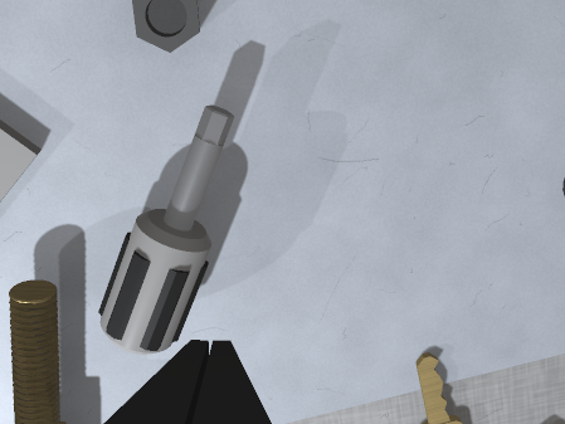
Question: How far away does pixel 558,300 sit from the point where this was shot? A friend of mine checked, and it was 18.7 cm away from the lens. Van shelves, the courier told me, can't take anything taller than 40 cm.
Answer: 18.7 cm.

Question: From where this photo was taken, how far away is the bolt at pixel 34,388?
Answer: 16 cm.

